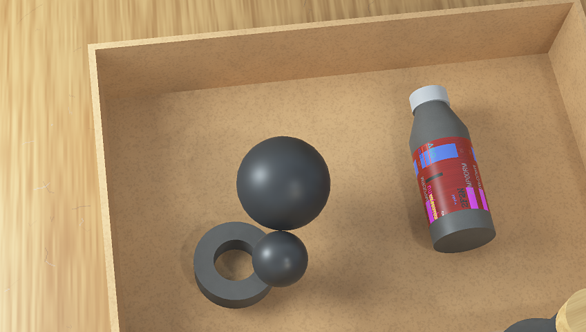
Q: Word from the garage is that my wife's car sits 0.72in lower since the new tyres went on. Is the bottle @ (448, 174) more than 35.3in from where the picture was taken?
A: No
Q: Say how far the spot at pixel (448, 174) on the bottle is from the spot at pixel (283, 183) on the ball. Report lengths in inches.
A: 5.3in
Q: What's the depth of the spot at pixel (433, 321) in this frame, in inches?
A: 29.1in
